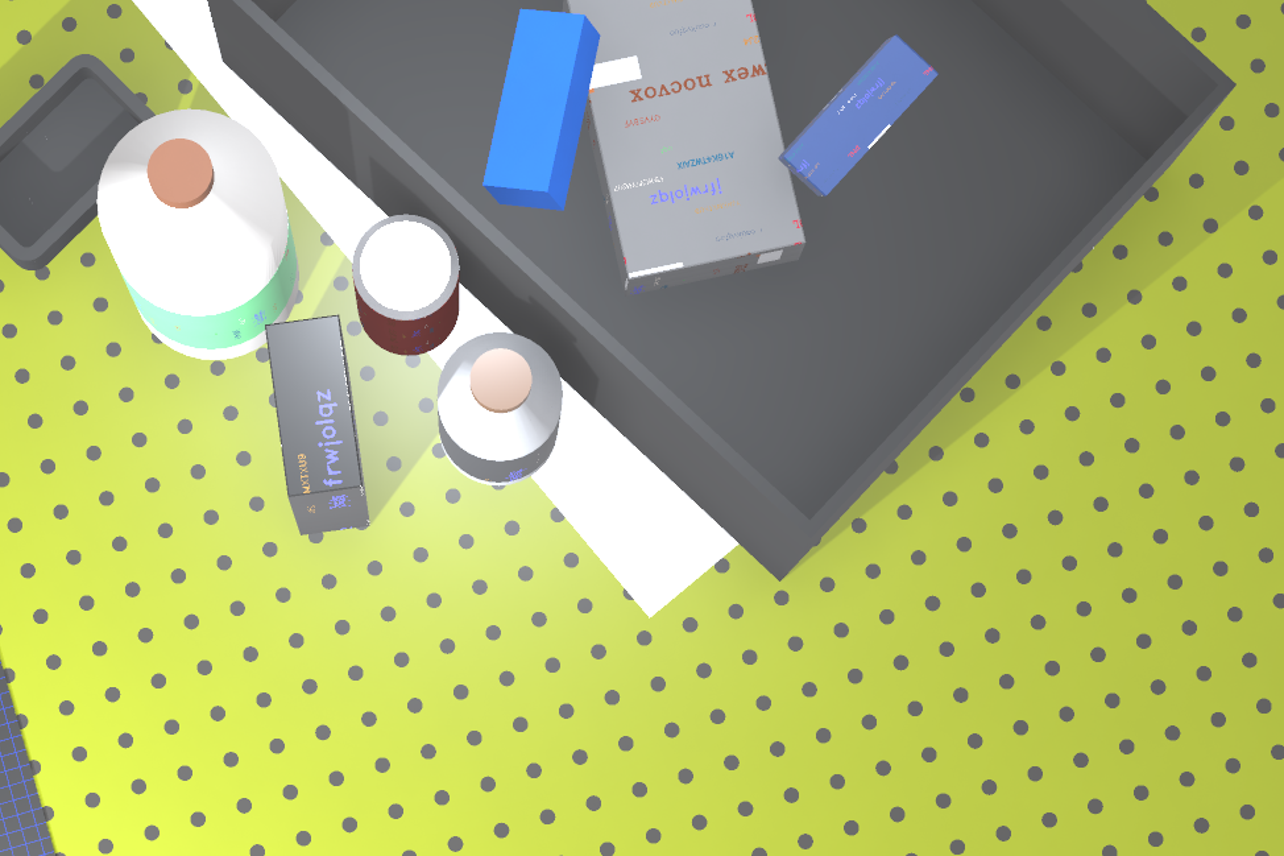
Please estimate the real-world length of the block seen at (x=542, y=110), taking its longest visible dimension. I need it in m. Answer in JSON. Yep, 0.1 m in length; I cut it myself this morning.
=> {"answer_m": 0.1}
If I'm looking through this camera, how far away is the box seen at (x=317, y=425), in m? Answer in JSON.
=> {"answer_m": 2.27}
